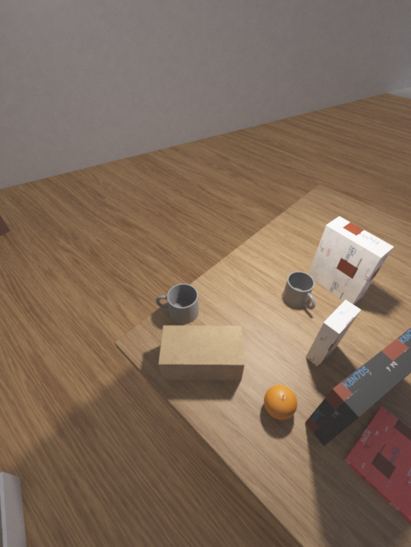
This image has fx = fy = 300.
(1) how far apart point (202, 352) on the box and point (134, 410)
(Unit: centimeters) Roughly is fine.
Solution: Approximately 85 cm
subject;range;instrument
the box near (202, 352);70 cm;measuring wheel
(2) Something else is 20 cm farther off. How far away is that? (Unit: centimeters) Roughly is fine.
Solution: 90 cm
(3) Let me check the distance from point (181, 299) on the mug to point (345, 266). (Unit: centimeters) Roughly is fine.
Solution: Approximately 47 cm
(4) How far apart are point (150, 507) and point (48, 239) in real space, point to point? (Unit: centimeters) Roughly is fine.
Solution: Approximately 175 cm
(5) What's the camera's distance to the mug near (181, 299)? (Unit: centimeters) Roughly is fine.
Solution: Approximately 90 cm
